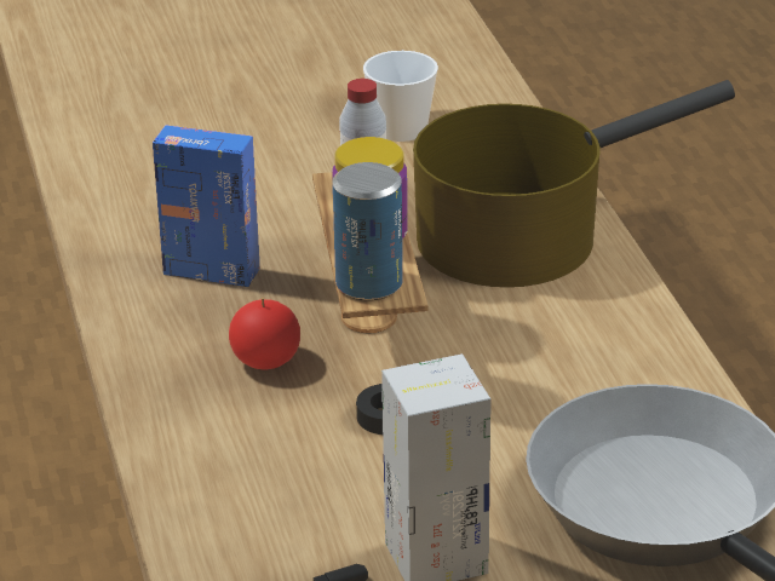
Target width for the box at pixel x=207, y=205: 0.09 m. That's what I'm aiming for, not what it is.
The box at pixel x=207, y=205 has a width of 0.11 m.
